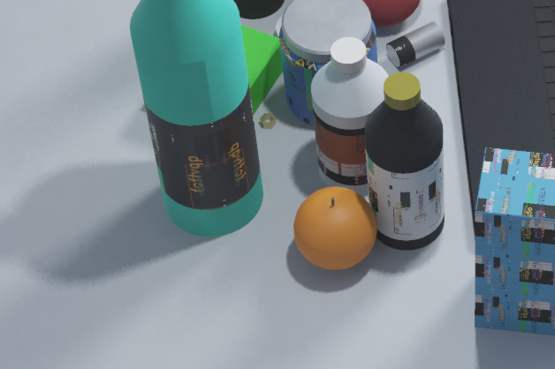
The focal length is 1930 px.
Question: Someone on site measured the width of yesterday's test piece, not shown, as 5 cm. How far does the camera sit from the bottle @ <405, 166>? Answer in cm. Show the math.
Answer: Real size ≈ 6.3 cm
Opposite edges: (367, 163), (442, 159)
Size in the image = √((442 - 367)² + (163 - 159)²) = 75 px
Distance = focal length · real size / size in the image = 1930 · 6.3 / 75 = 162.1 cm
